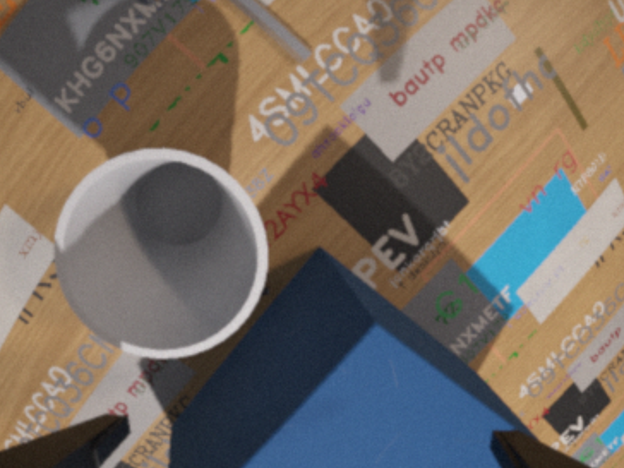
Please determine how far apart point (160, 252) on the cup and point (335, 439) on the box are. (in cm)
12 cm
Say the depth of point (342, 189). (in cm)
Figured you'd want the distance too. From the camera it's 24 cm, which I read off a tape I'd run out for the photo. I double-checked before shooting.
It's 24 cm away.
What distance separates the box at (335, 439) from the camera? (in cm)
It's 17 cm away.
